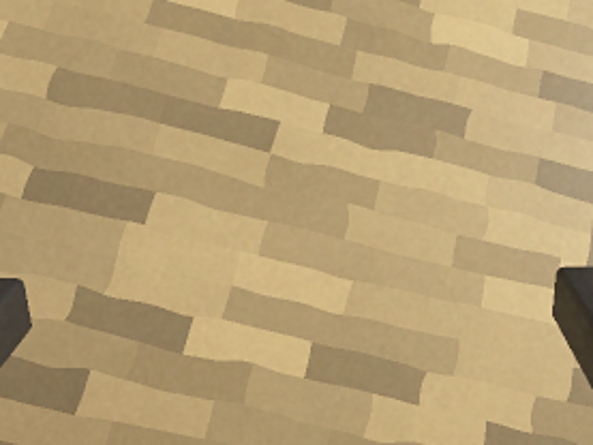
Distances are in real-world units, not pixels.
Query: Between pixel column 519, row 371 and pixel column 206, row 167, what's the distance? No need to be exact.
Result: about 0.15 m
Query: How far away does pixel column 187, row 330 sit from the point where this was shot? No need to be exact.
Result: about 0.26 m
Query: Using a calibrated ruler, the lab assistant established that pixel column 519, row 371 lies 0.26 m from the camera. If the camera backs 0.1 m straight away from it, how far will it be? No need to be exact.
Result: 0.36 m
